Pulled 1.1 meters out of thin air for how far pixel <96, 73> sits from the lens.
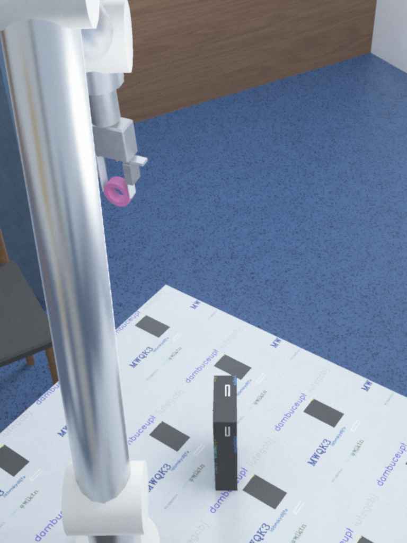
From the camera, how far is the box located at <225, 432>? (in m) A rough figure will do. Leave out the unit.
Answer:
1.15
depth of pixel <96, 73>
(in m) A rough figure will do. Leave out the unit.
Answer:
1.08
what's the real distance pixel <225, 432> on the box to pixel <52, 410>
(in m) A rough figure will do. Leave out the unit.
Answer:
0.39
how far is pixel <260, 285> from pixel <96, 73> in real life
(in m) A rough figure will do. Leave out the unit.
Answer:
1.9
